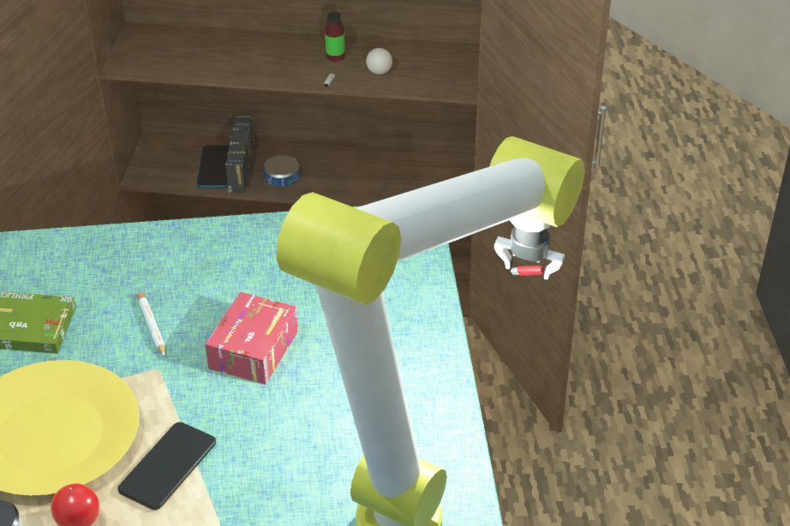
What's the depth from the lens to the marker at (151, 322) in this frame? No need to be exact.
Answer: about 2.3 m
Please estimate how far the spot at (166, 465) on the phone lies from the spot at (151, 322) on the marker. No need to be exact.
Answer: about 0.3 m
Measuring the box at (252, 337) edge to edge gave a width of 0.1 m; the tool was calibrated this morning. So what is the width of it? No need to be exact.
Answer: 0.1 m
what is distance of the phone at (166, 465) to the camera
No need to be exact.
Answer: about 1.9 m
